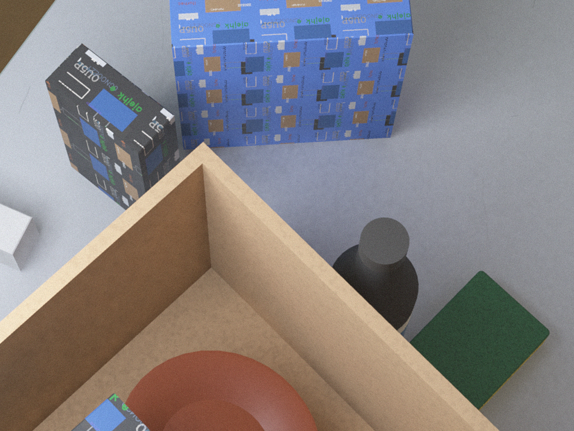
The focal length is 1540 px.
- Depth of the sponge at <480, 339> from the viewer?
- About 1.127 meters
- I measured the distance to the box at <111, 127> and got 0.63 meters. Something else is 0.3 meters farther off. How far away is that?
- 0.93 meters
